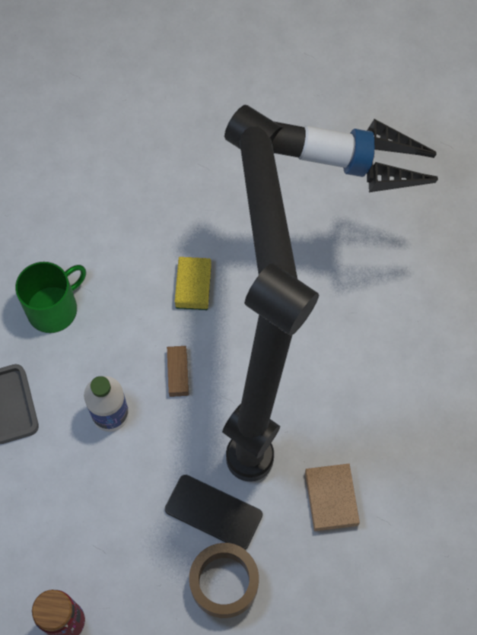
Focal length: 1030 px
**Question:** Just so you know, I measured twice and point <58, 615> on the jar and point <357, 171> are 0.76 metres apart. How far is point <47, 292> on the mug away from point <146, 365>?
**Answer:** 0.22 metres.

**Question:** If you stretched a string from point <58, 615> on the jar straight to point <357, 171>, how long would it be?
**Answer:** 0.76 metres.

